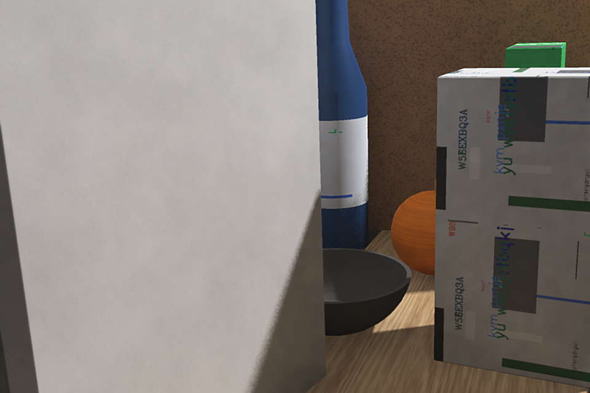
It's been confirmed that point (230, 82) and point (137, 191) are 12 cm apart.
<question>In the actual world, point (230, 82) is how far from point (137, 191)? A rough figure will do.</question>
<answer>12 cm</answer>
